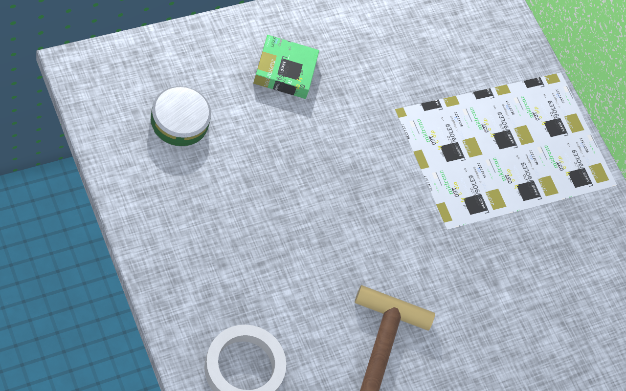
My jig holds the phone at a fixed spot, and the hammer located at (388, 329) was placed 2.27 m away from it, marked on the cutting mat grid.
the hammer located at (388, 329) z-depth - 2.27 m
